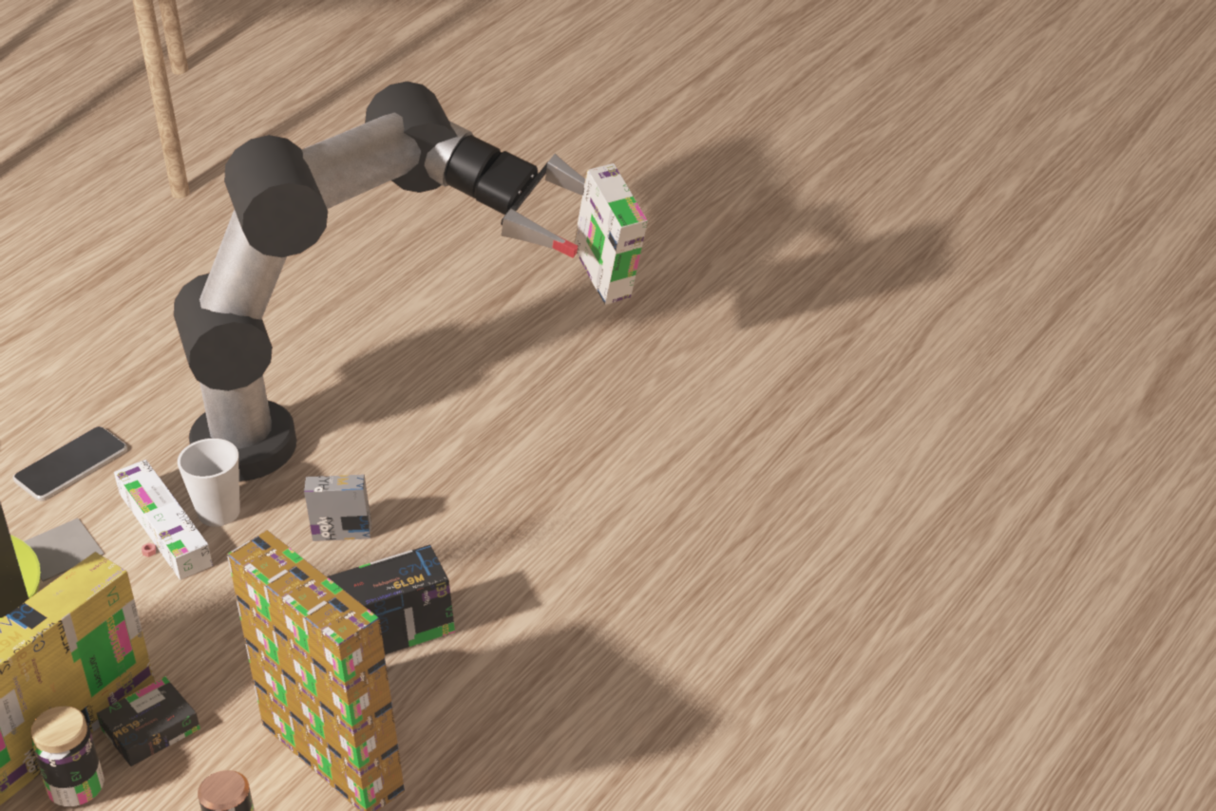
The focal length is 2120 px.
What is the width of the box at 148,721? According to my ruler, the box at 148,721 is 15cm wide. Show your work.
Actual size ≈ 15.0 cm (as stated)
So the width is 15.0 cm.
